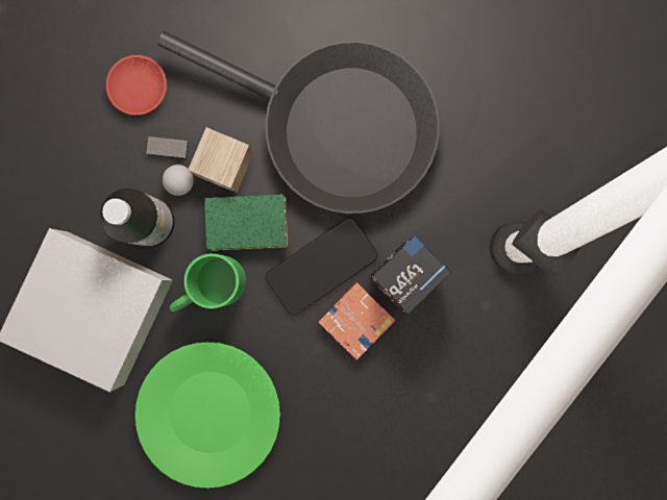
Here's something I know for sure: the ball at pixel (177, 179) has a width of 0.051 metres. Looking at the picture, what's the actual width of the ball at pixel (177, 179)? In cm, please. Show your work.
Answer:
Real size = 5.1 cm (as stated)
No estimate is needed, so the answer is 5.1 cm.
